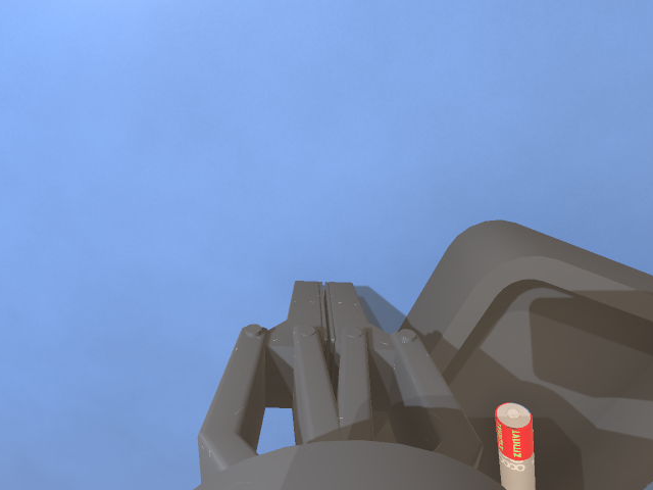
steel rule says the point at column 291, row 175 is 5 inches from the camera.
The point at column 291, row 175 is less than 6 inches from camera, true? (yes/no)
Yes
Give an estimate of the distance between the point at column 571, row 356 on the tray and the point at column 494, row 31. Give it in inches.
5 inches
